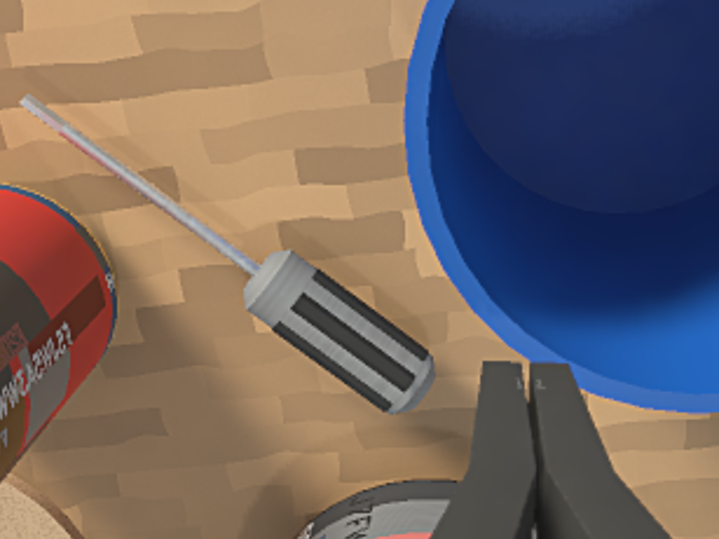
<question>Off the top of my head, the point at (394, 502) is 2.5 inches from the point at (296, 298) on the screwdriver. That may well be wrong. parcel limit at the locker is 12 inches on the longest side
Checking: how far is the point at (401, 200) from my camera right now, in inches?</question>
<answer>Estimated at 9.1 inches.</answer>
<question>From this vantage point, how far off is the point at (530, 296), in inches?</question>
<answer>Somewhere near 6.2 inches.</answer>
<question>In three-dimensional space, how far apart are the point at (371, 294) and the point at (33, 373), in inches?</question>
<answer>My estimate is 3 inches.</answer>
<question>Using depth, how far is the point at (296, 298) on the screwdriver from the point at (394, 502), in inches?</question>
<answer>About 2.2 inches, straight-line.</answer>
